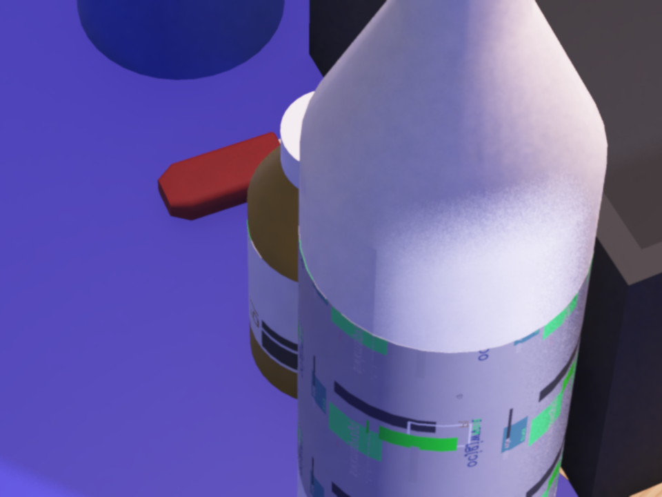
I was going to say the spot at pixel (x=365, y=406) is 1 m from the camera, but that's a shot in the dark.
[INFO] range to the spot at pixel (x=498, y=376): 0.696 m.
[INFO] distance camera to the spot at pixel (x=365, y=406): 0.714 m.
